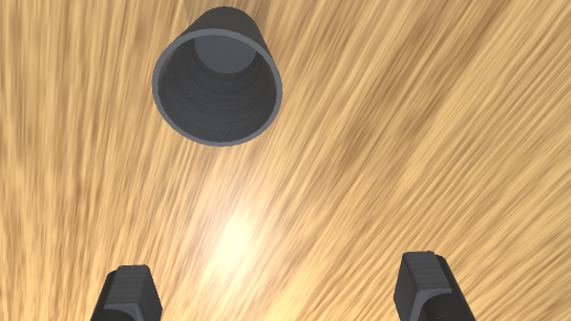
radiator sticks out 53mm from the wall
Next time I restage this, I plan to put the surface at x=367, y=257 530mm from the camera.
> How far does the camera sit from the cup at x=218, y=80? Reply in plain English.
In camera coordinates, the cup at x=218, y=80 has a depth of 267mm.
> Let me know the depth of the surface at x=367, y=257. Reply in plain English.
The distance from the camera to the surface at x=367, y=257 is 407mm.
